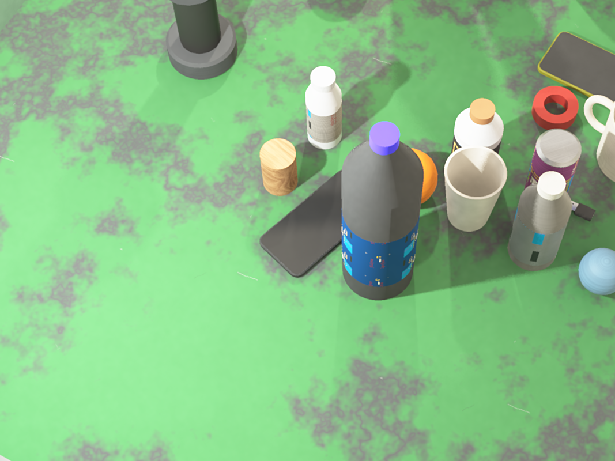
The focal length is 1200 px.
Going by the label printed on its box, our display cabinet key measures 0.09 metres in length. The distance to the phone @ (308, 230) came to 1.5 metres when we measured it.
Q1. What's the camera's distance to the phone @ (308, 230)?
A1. 1.5 metres.

